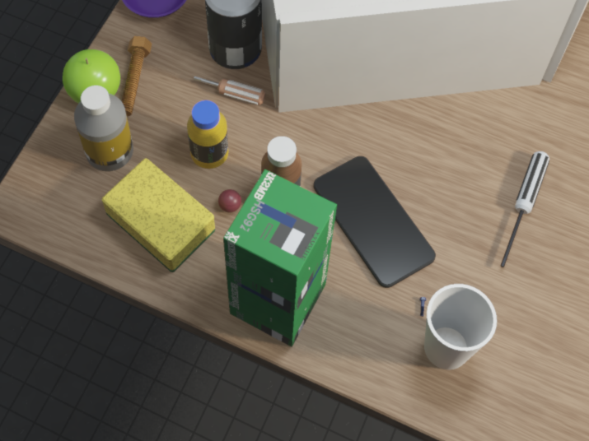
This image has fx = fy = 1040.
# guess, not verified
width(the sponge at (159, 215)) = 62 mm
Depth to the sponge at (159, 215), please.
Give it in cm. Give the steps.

Real size: about 7.6 cm
Opposite edges: (135, 239), (182, 188)
Apparent size = sqrt((182 - 135)^2 + (239 - 188)^2) = 69 px
Distance from the camera = focal length * real size / apparent size = 1040 * 7.6 / 69 = 114.6 cm
